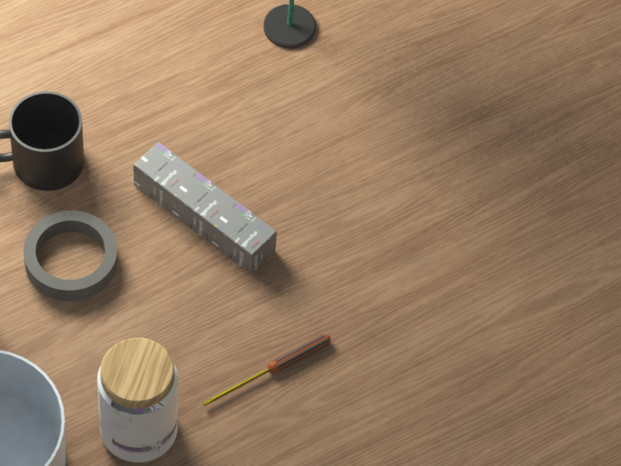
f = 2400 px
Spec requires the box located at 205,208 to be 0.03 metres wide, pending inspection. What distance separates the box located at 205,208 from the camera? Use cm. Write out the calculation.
Actual size ≈ 5.5 cm
Opposite edges: (189, 226), (219, 188)
Size in pixels = √((219 - 189)² + (226 - 188)²) = 48 px
Depth = focal length · actual size / size in pixels = 2400 · 5.5 / 48 = 275.0 cm
